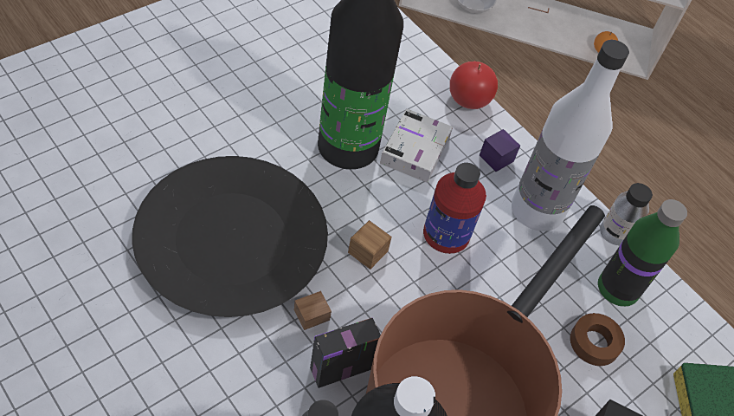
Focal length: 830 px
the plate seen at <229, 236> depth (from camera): 106.3 centimeters.
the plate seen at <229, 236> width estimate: 24.2 centimeters.
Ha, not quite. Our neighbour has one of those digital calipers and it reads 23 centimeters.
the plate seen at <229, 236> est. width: 23 centimeters.
